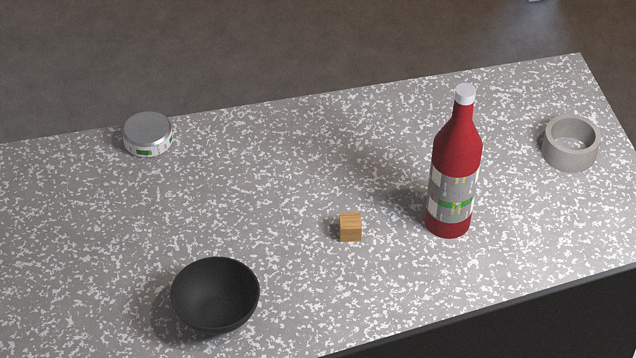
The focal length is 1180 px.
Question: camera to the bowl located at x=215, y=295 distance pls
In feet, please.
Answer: Around 6 feet

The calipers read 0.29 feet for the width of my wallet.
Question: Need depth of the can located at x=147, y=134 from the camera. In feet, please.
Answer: Around 6.6 feet

